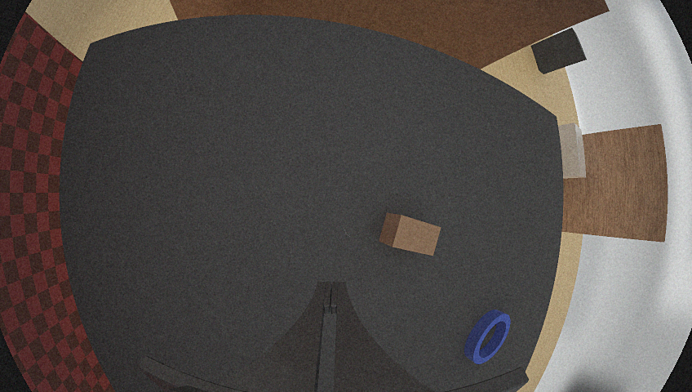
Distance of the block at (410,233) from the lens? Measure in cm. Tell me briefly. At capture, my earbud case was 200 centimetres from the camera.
The depth of the block at (410,233) is 22.1 centimetres.
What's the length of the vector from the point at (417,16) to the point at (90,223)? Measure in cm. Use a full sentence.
From the point at (417,16) to the point at (90,223) it is 76 centimetres.
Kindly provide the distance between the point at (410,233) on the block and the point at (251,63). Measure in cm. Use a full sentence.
The direct distance between the point at (410,233) on the block and the point at (251,63) works out to 24.1 centimetres.
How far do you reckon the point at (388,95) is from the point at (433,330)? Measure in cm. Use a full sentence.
The vector from the point at (388,95) to the point at (433,330) has a length of 31.8 centimetres.
